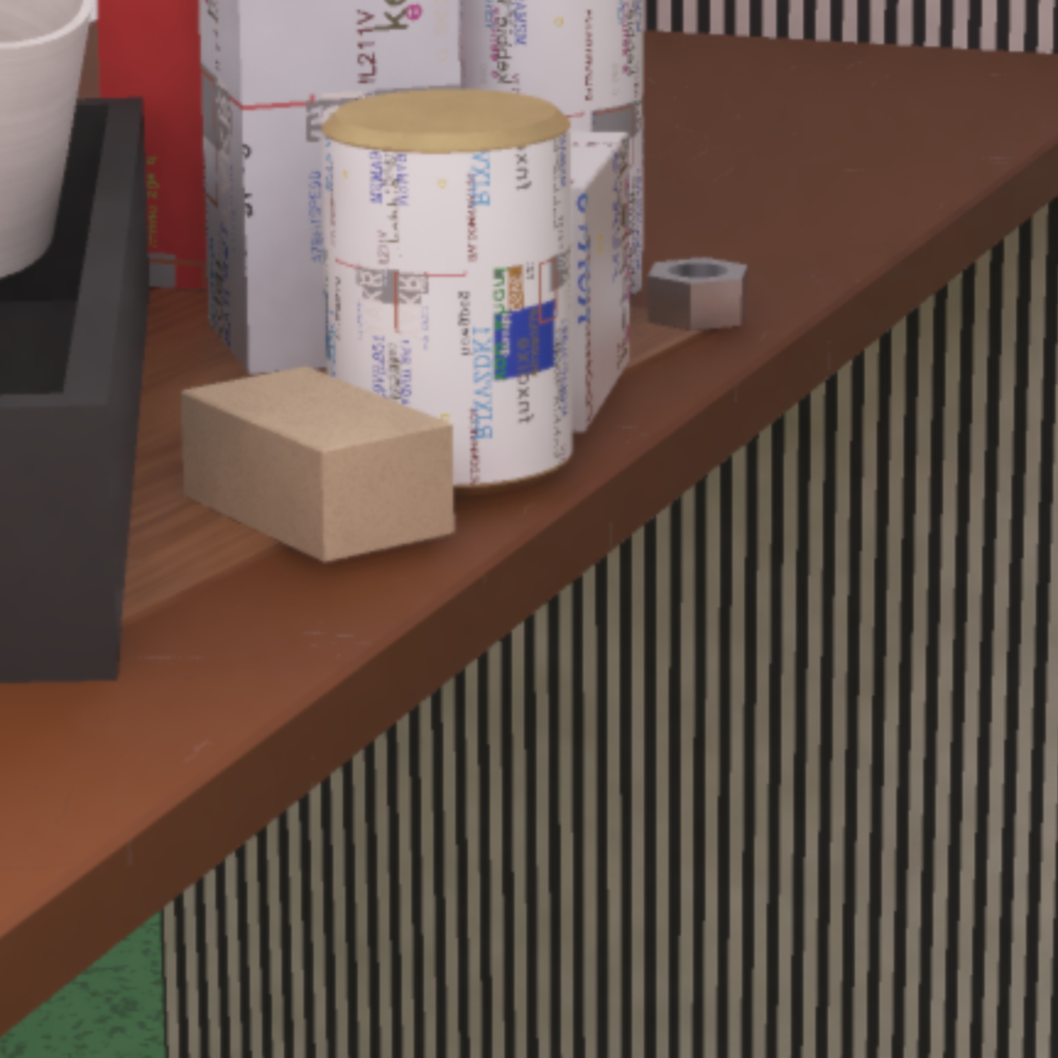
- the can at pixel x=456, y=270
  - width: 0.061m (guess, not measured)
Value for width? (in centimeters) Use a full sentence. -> The true width of the can at pixel x=456, y=270 is 7.2 cm.
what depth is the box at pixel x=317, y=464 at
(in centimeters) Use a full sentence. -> Along the camera's viewing axis, the box at pixel x=317, y=464 is 102.9 cm out.
